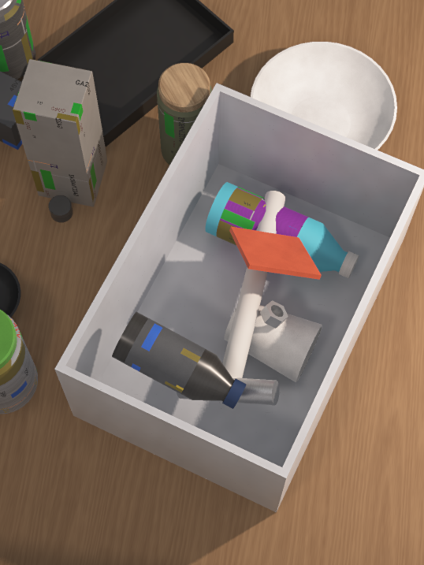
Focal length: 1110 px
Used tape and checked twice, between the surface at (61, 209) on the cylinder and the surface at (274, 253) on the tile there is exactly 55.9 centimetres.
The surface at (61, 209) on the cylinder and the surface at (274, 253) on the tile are 55.9 centimetres apart.
